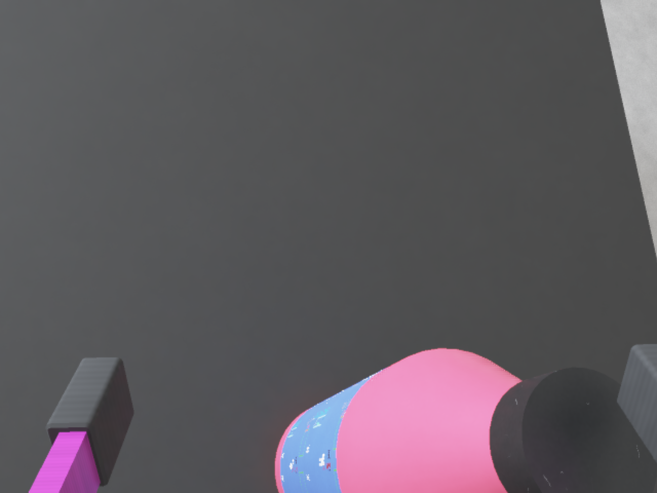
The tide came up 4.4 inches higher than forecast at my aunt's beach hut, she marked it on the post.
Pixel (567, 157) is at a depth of 16 inches.
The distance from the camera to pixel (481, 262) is 14.1 inches.
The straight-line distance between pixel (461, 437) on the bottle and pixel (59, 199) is 9.9 inches.
